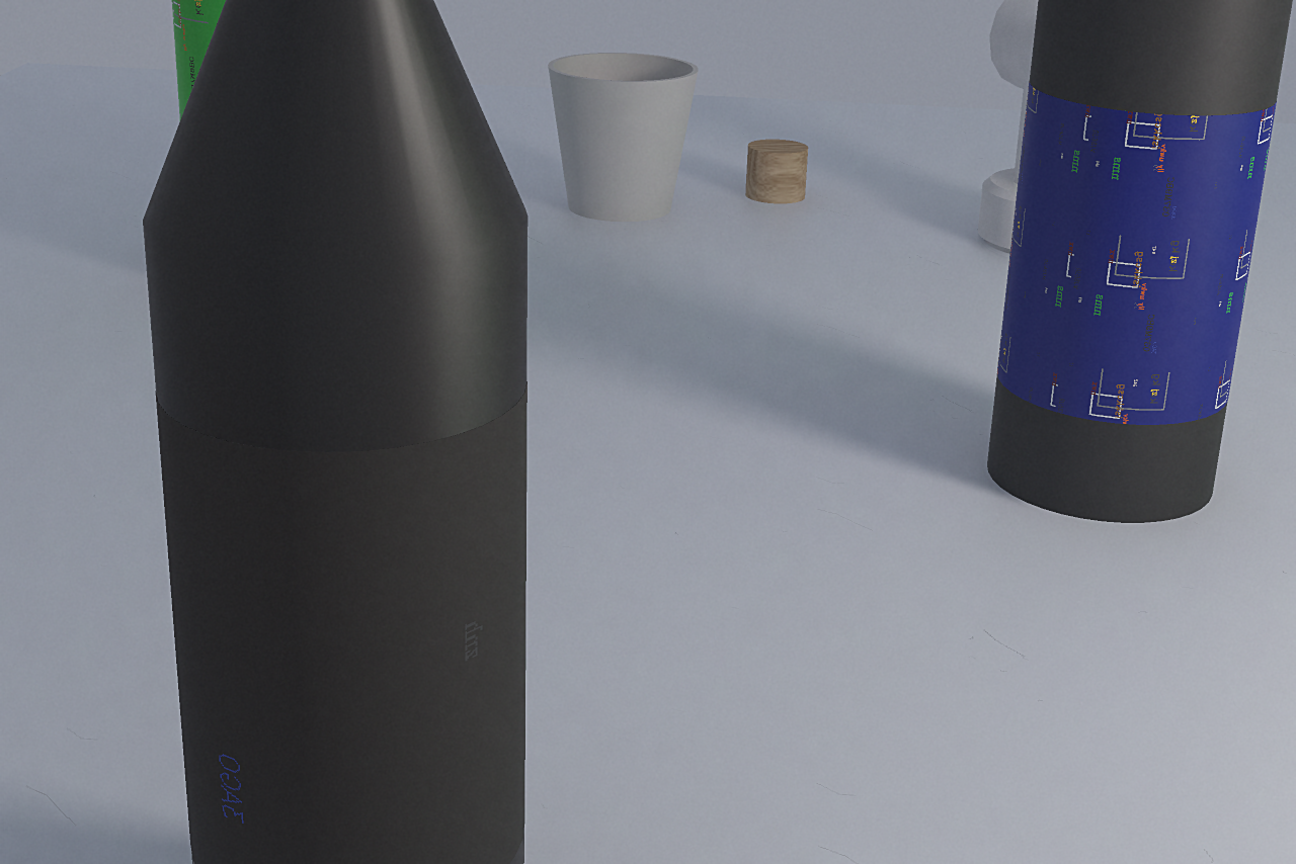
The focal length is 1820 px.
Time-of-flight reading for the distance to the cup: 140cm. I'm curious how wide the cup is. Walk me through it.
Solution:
Distance ≈ 140.0 cm (from the question)
Opposite edges: (558, 137), (684, 137)
Size in the image = 684 − 558 = 126 px
Physical size = distance × size in the image / focal length = 140.0 × 126 / 1820 = 9.7 cm
